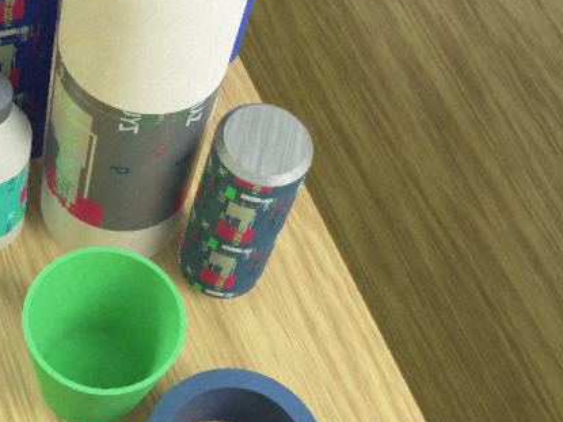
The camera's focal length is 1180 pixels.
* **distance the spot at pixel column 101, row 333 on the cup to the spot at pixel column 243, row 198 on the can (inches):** 5.1
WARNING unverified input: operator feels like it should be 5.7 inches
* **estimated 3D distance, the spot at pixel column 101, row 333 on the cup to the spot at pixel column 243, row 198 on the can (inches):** 5.1
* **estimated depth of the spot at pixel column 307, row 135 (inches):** 24.6
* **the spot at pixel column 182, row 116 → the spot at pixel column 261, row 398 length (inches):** 6.3
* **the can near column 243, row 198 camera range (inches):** 24.3
